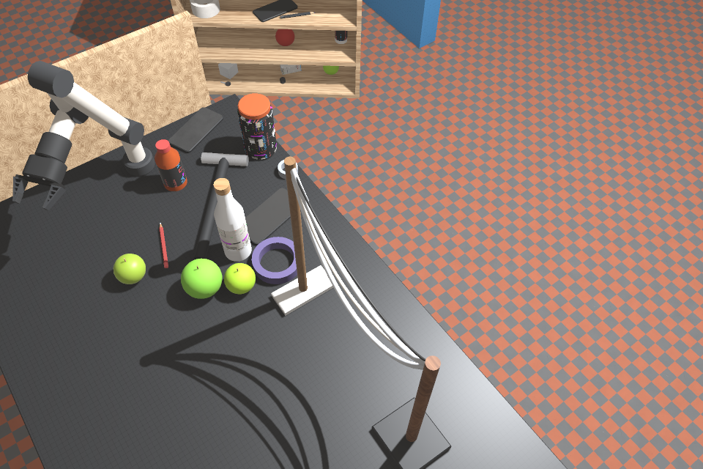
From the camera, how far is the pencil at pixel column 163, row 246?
approx. 1.39 m
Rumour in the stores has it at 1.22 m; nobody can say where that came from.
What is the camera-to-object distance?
approx. 1.39 m
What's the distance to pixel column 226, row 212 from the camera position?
approx. 1.25 m
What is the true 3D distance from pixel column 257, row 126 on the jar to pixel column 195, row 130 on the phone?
approx. 0.23 m
